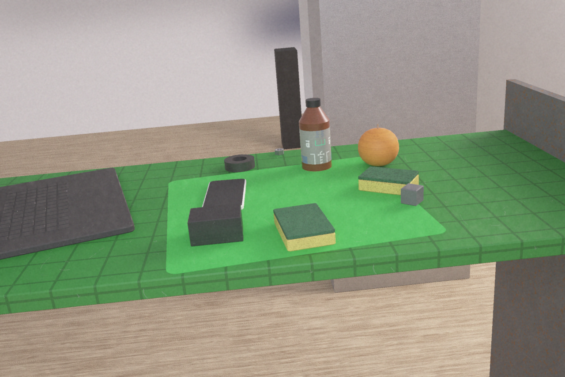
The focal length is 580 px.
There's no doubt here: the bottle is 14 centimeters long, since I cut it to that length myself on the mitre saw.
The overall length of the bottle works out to 14 centimeters.
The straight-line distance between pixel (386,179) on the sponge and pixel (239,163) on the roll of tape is 32 centimeters.
